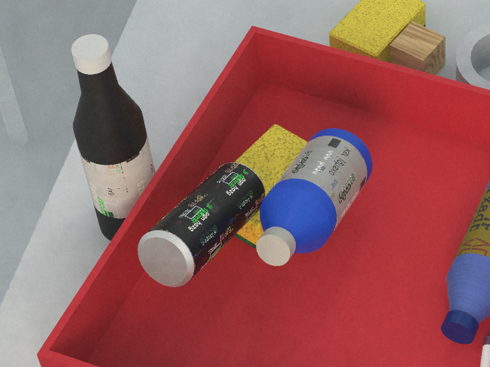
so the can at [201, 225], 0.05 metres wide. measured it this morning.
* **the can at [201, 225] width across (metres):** 0.05
